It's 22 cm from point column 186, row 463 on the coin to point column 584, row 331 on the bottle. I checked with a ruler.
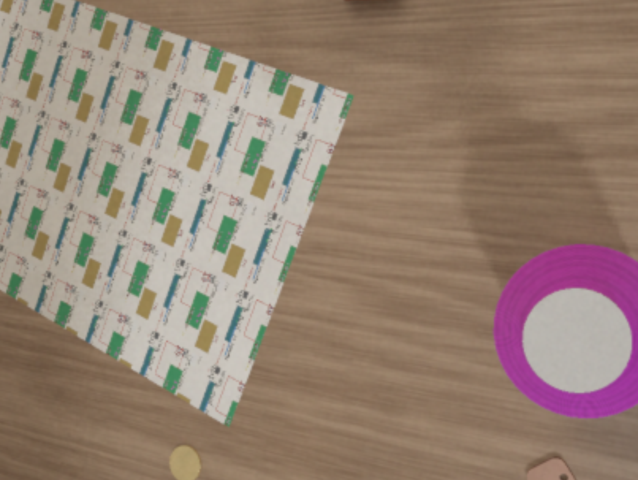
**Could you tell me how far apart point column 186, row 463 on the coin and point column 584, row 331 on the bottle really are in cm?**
22

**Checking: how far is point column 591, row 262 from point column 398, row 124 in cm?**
12.5

